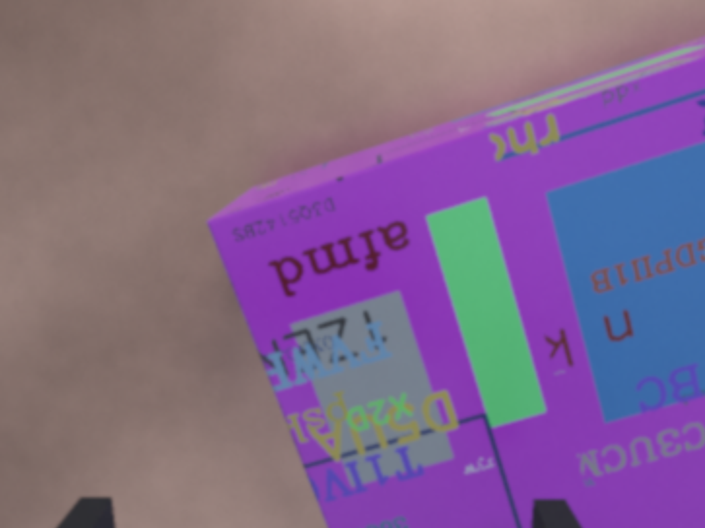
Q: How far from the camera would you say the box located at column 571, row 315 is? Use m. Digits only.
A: 0.156
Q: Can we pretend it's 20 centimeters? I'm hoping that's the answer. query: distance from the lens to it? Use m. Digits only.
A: 0.156
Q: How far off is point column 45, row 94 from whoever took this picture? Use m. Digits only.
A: 0.21
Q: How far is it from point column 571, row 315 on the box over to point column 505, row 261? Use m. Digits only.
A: 0.023
